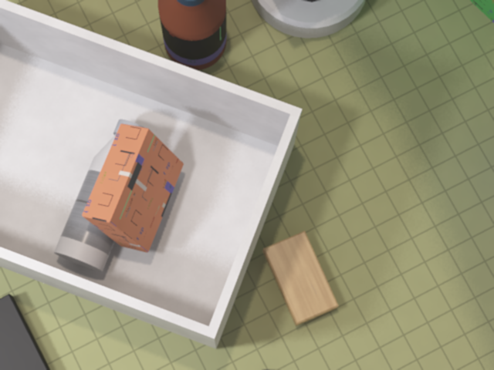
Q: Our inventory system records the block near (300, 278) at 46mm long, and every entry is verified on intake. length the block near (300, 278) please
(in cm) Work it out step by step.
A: Actual size ≈ 4.6 cm (from the question)
No estimate is needed, so the answer is 4.6 cm.
